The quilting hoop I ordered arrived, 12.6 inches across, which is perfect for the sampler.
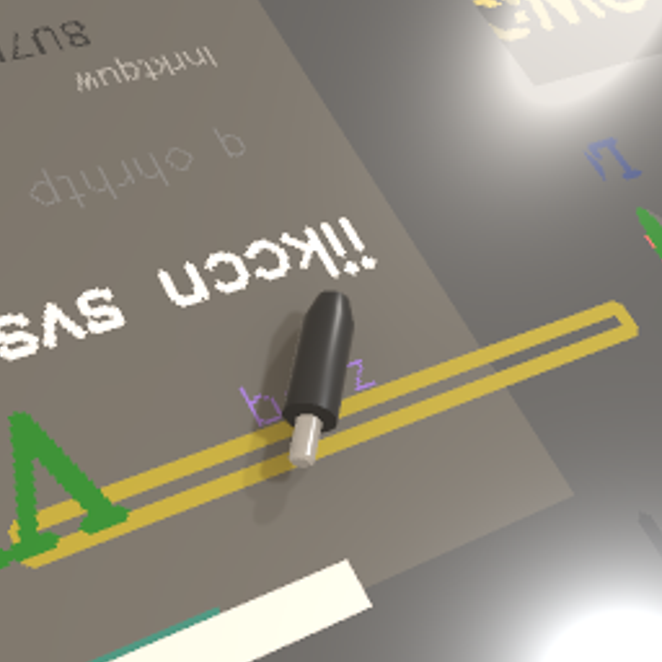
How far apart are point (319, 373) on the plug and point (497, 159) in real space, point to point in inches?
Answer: 3.8
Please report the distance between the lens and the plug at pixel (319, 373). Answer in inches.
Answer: 9.7
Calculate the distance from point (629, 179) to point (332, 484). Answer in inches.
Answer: 5.2
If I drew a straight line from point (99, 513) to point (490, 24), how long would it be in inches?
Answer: 7.5
